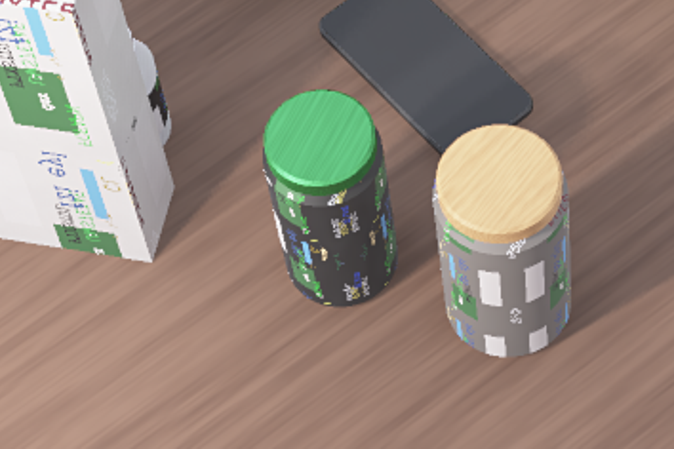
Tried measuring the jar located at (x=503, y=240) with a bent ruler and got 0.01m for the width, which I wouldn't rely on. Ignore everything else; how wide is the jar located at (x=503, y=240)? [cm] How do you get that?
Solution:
Depth ≈ 139.5 cm
Opposite edges: (438, 243), (567, 239)
Span in pixels = √((567 − 438)² + (243 − 239)²) = 129 px
Focal length ≈ 2510 px
Actual span = depth × span in pixels ÷ focal length = 139.5 × 129 ÷ 2510 = 7.2 cm
